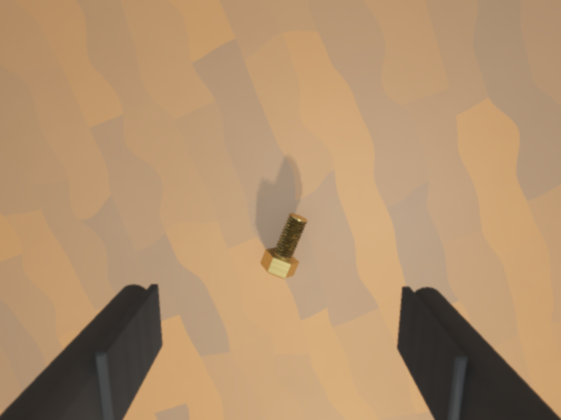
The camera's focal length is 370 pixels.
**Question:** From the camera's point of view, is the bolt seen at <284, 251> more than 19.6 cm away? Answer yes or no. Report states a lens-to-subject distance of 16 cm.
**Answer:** No

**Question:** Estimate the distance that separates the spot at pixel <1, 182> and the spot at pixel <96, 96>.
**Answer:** 6.2 cm

